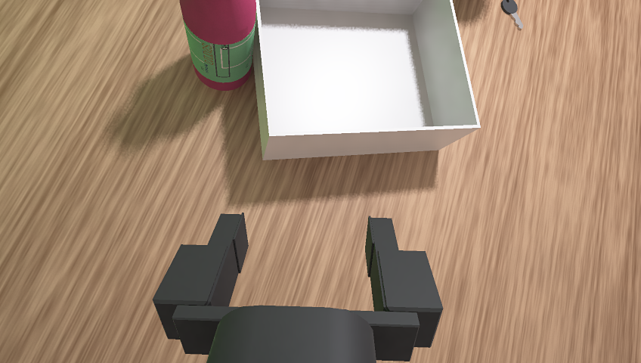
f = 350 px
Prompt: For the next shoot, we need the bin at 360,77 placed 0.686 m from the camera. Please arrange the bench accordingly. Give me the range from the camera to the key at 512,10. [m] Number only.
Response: 0.402

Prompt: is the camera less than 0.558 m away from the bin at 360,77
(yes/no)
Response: Yes

